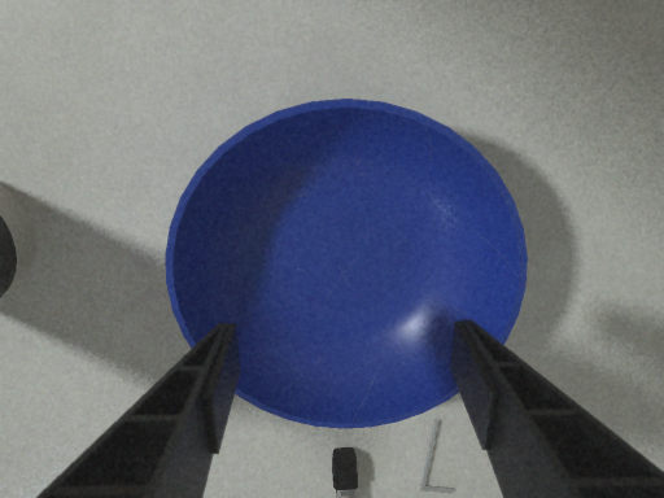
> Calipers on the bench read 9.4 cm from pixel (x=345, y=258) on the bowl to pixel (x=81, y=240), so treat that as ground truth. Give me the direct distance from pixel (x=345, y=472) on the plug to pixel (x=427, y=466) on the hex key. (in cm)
3.5
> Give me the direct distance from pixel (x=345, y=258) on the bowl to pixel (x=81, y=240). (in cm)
9.4
